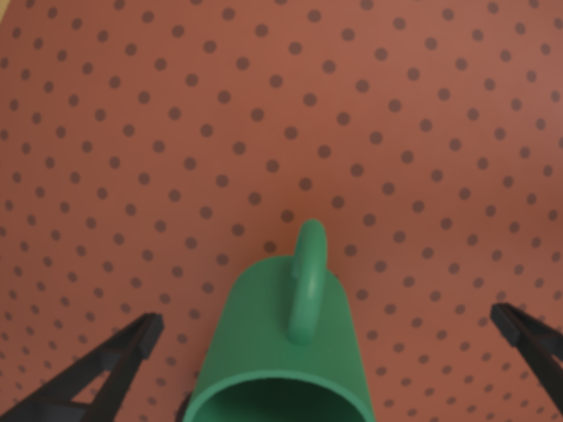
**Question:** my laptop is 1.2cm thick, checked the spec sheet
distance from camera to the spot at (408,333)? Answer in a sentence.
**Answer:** Its depth is about 25cm.

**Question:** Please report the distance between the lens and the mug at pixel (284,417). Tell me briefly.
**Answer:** Roughly 21cm.

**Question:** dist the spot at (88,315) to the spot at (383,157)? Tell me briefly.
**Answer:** Looks like 21cm.

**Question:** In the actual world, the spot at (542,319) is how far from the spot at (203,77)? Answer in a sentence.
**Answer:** They're about 27cm apart.

